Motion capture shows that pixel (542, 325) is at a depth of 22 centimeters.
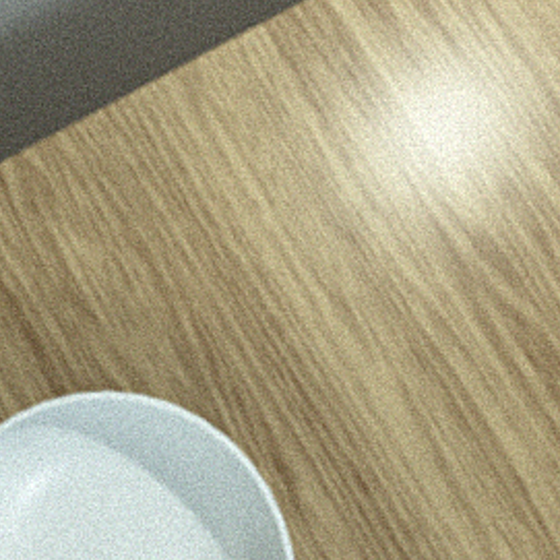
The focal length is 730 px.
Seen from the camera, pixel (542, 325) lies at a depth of 22 centimeters.
